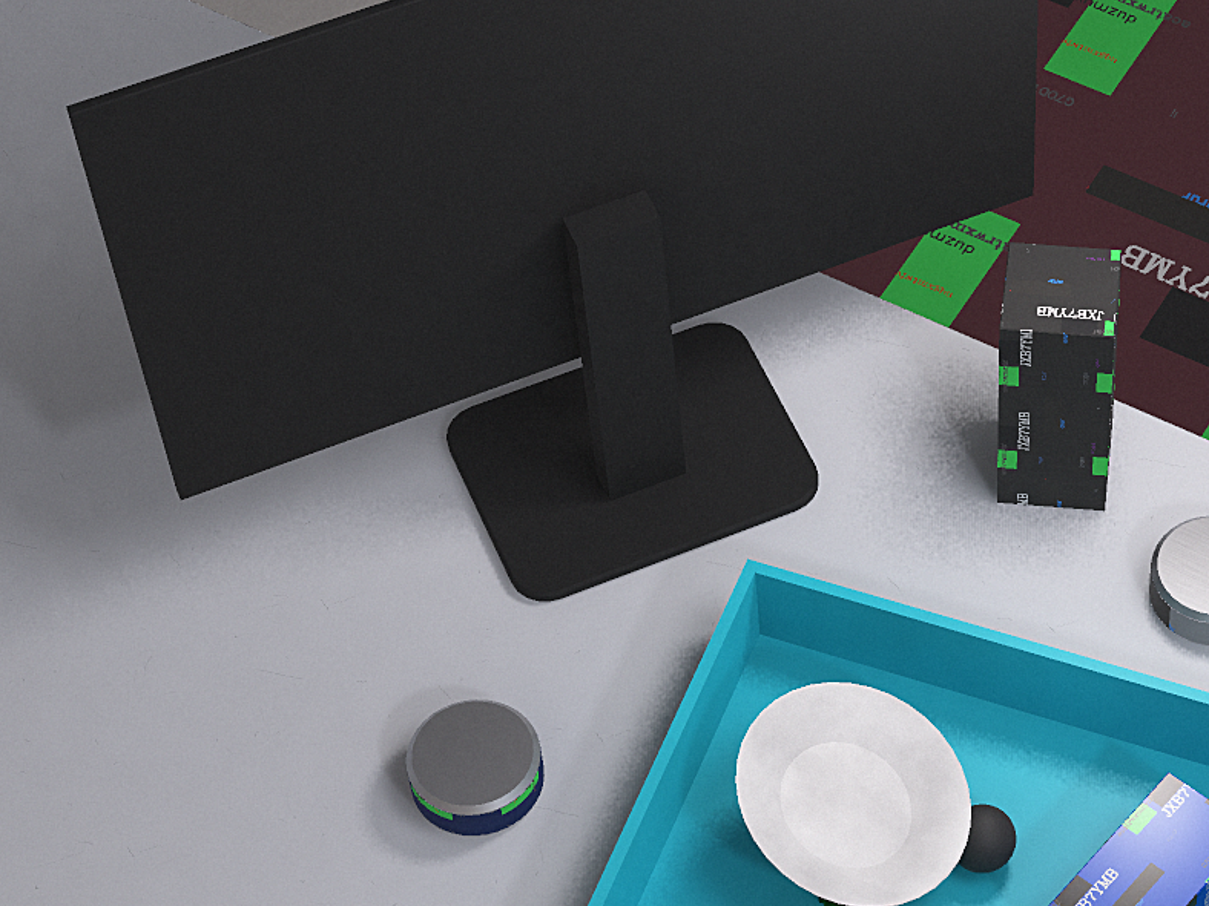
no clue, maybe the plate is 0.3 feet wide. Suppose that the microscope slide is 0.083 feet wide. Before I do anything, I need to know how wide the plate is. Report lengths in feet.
0.5 feet
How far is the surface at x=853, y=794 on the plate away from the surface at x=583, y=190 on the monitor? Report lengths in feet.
1.3 feet
